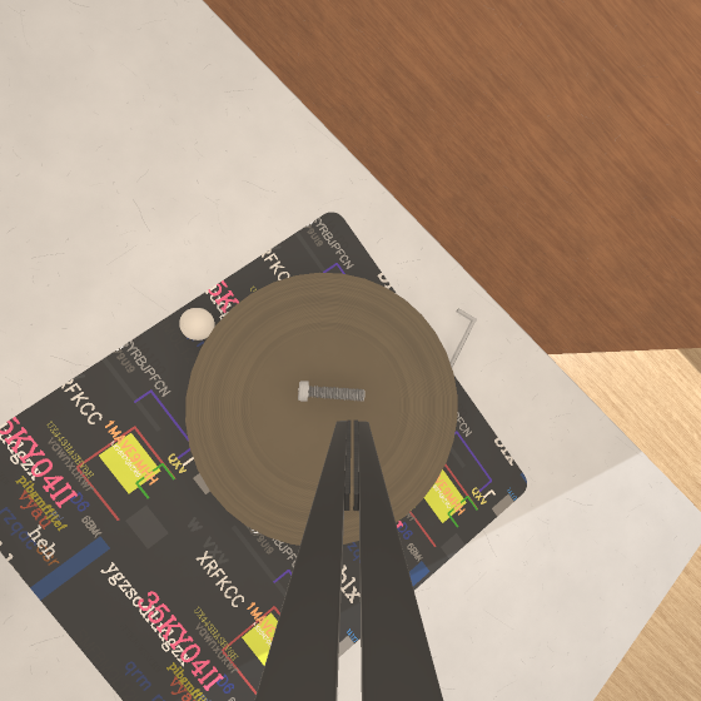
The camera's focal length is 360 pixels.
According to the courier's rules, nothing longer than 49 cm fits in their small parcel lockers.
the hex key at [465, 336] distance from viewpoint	37 cm
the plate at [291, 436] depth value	34 cm
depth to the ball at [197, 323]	31 cm
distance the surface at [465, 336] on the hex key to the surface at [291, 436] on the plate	20 cm
